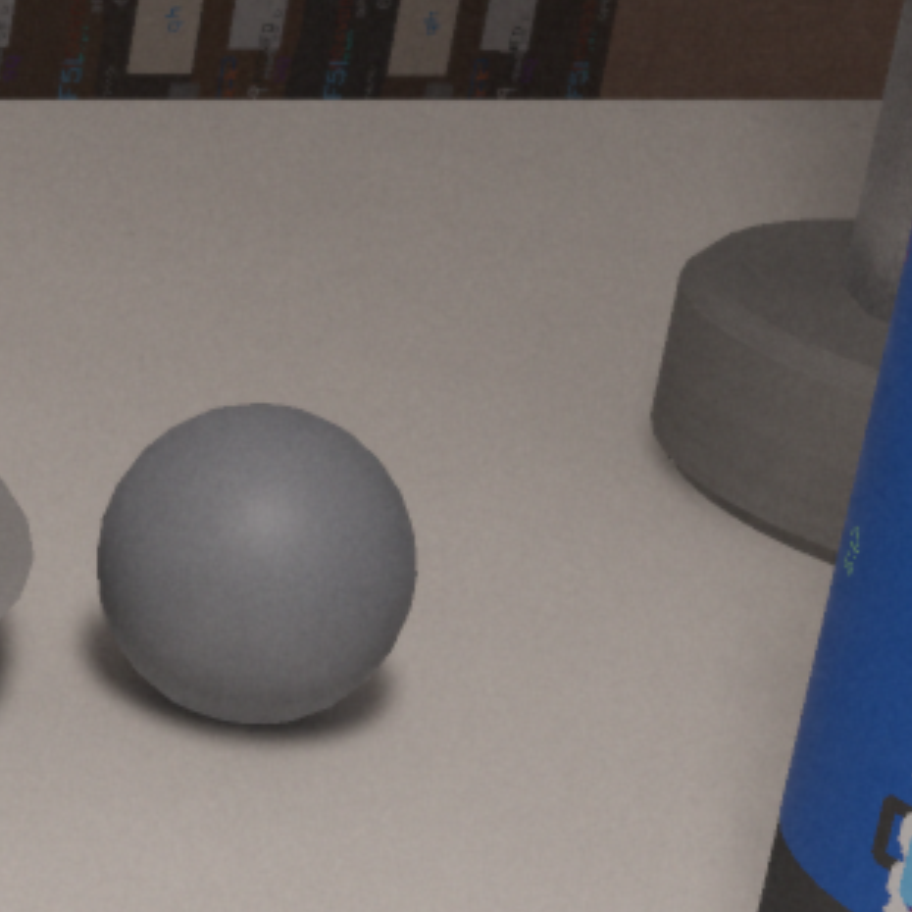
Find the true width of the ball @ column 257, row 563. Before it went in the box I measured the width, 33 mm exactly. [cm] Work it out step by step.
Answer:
True span ≈ 3.3 cm (given)
So the width is 3.3 cm.
